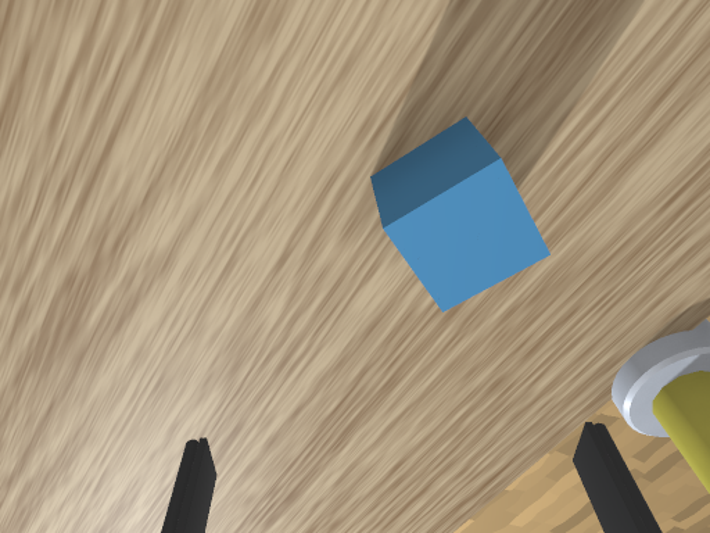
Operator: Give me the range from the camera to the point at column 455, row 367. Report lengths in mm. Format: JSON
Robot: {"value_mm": 363}
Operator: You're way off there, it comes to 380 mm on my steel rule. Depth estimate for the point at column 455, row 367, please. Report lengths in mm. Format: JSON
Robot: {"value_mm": 380}
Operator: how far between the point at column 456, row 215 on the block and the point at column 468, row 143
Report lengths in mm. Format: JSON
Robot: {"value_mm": 40}
